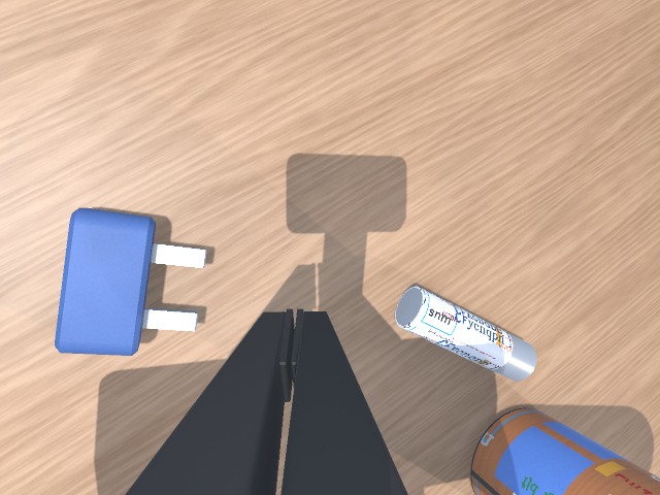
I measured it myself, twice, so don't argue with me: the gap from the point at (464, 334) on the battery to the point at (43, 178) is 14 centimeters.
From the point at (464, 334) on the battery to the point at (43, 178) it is 14 centimeters.
